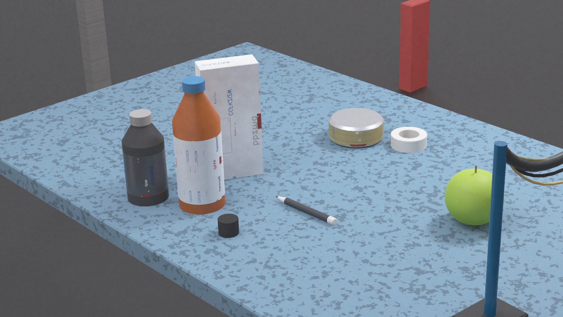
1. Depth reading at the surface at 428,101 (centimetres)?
360
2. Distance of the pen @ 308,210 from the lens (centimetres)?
141
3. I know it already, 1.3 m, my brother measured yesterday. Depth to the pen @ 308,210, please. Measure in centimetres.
130
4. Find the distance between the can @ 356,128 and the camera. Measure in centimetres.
146
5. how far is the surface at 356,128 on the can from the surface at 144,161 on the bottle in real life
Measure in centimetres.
32
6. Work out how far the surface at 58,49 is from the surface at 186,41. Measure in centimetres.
48
